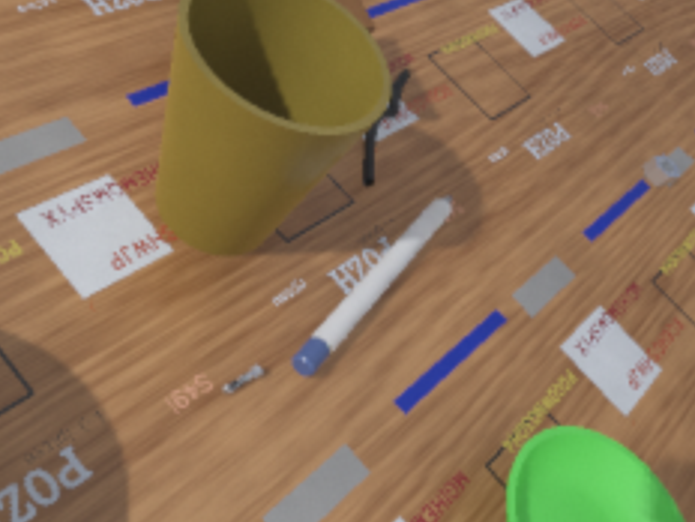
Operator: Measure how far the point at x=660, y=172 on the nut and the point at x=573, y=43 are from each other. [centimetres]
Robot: around 11.4 centimeters
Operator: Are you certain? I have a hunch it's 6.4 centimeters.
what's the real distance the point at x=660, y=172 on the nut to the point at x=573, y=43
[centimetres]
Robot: around 11.4 centimeters
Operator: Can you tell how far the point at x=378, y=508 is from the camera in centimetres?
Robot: around 22.6 centimeters
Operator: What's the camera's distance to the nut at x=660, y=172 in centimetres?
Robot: around 43.5 centimeters
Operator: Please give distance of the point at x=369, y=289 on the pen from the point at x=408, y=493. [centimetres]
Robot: around 8.2 centimeters
